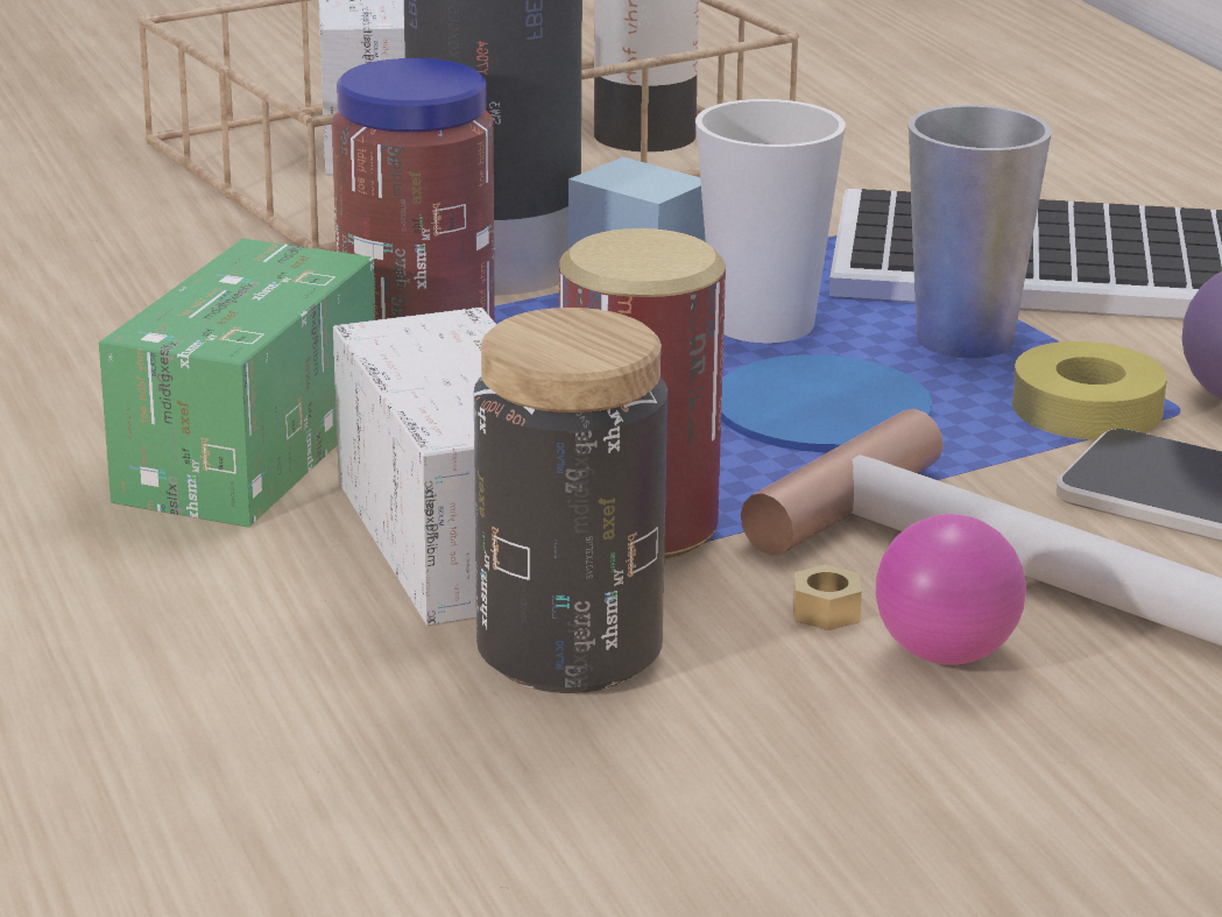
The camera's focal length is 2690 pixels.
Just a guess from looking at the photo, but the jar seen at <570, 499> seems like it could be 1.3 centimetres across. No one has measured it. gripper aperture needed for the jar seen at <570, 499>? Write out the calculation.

Depth ≈ 97.5 cm
Edges: (475, 500), (664, 500)
Apparent size = 664 - 475 = 189 px
Actual size = depth · apparent size / focal length = 97.5 · 189 / 2690 = 6.9 cm
